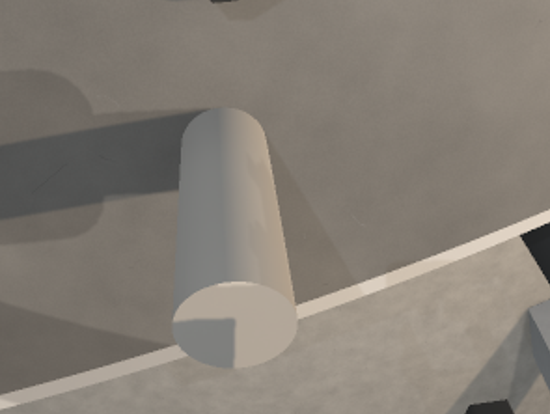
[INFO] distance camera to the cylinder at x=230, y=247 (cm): 14
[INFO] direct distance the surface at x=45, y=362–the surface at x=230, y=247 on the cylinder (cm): 17
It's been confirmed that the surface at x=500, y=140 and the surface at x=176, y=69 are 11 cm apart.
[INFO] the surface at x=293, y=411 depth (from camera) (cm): 161
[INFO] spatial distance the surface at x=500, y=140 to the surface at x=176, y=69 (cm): 11
